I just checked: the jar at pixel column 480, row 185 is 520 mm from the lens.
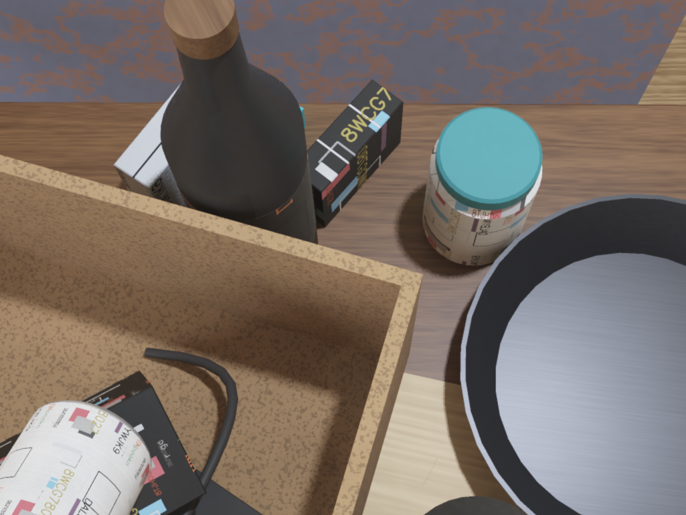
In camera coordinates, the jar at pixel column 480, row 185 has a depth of 520 mm.
